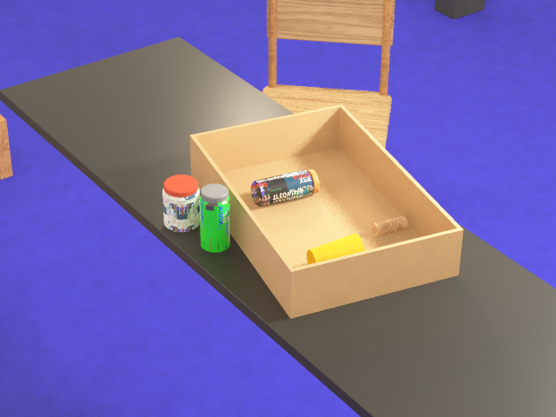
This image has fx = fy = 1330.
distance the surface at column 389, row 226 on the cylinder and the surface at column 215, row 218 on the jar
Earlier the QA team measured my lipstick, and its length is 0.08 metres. 0.4 metres.
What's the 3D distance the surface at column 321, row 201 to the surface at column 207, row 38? 2.89 metres.
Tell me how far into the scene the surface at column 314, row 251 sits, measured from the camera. 2.85 metres.
